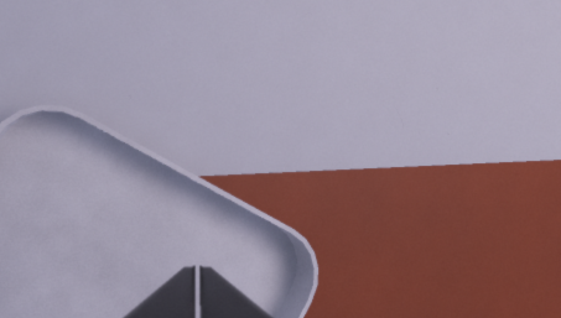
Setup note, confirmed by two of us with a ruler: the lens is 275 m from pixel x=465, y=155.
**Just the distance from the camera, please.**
275 m can't be right. It looks like about 275 millimetres.

